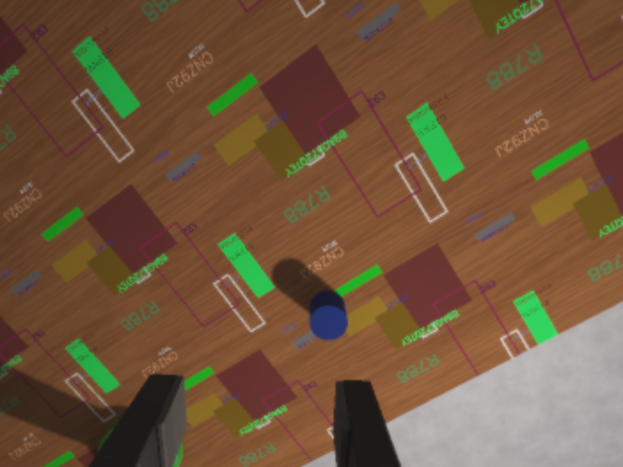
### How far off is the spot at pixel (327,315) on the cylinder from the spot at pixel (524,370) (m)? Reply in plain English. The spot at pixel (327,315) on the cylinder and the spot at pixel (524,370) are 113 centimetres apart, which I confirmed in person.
You said it's 1.13 m.

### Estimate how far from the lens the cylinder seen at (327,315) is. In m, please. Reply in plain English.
The depth is 0.381 m.

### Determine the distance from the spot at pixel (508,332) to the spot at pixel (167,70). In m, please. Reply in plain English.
0.402 m

